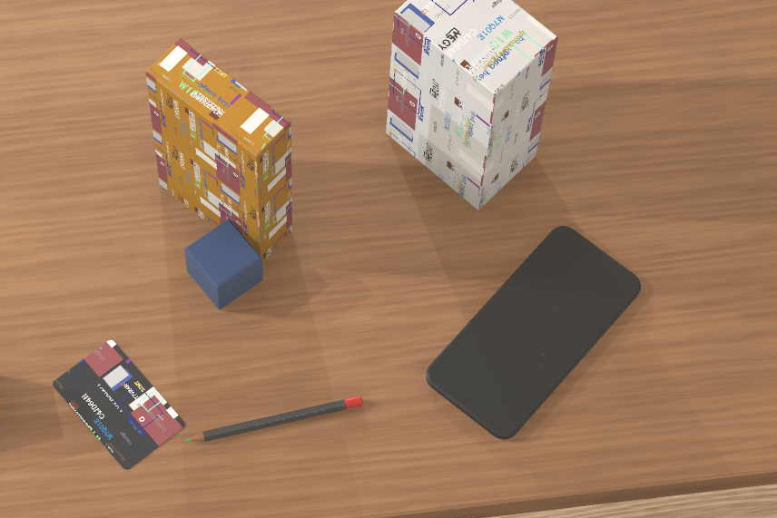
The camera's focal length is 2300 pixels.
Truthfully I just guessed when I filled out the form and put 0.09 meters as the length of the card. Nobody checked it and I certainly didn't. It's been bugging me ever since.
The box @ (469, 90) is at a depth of 1.54 meters.
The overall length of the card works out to 0.08 meters.
